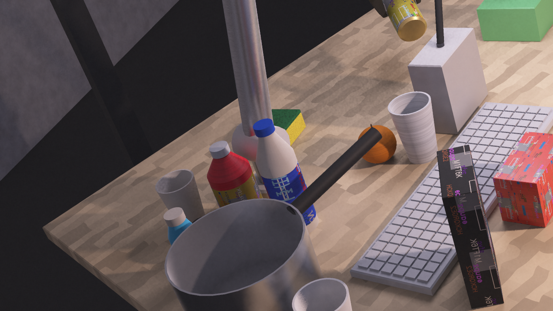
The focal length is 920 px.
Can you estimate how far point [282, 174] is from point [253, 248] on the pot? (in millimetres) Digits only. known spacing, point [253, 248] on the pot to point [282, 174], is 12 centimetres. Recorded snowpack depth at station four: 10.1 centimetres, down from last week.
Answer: 120
